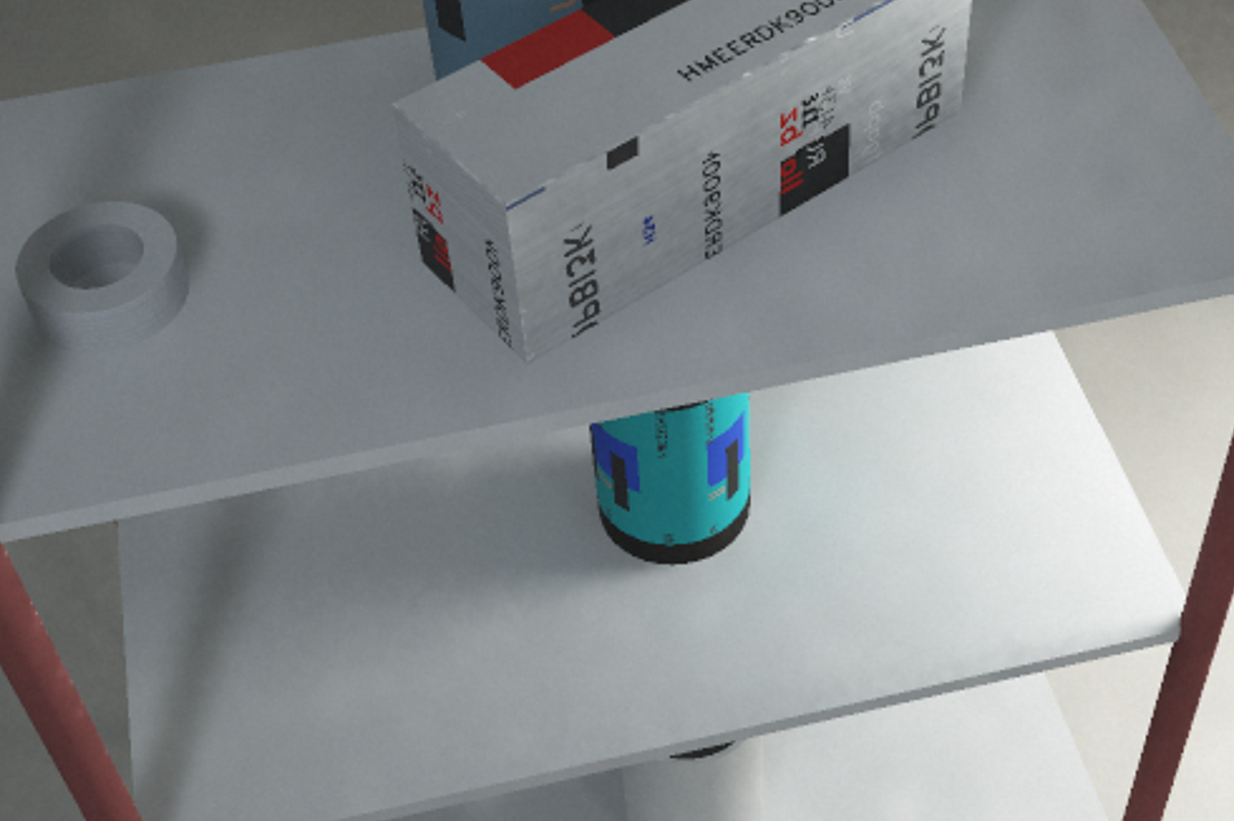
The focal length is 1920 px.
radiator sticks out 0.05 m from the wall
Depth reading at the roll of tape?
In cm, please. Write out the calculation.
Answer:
Physical span ≈ 5.3 cm
Endpoints: (27, 301), (180, 250)
Span in pixels = √((180 - 27)² + (301 - 250)²) = 161 px
Distance from the camera = focal length · physical span / span in pixels = 1920 · 5.3 / 161 = 63.2 cm
